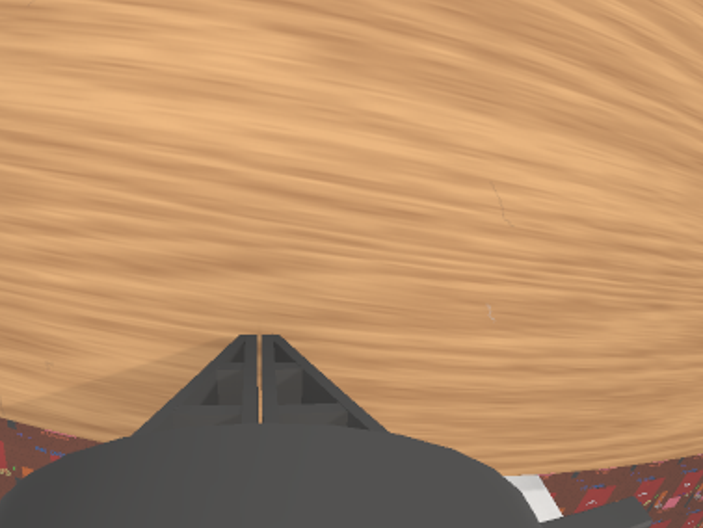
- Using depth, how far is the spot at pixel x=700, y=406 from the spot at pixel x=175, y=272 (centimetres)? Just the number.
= 17.4
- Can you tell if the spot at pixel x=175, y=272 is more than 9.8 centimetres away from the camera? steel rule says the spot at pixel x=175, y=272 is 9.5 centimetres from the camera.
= No
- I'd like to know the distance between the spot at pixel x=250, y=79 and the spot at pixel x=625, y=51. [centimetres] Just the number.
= 7.9
